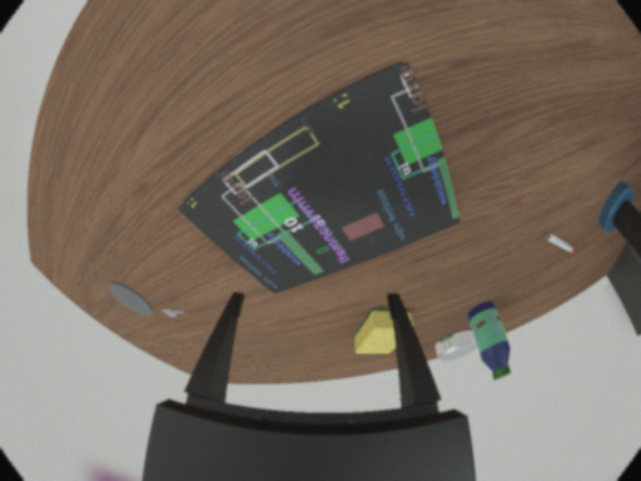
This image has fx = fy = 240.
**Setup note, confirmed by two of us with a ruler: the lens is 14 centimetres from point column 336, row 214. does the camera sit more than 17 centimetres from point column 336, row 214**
nope

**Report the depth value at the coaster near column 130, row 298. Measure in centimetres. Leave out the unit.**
24

